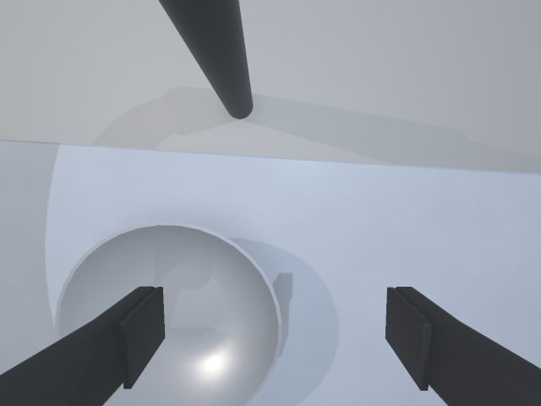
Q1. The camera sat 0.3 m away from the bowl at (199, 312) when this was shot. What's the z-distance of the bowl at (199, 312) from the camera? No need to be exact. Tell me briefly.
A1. That's 0.3 m.

